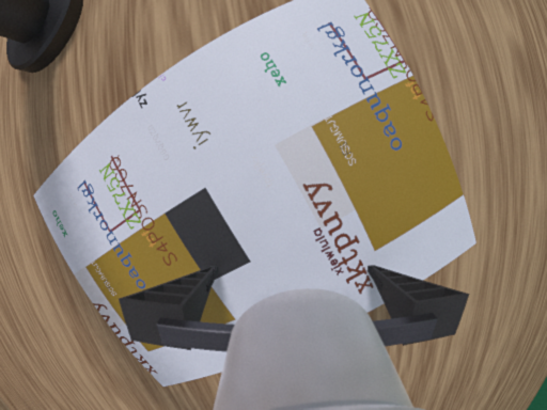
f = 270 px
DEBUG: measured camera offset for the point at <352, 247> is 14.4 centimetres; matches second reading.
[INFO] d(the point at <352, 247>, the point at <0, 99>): 30.7 centimetres
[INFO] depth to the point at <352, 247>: 14.4 centimetres
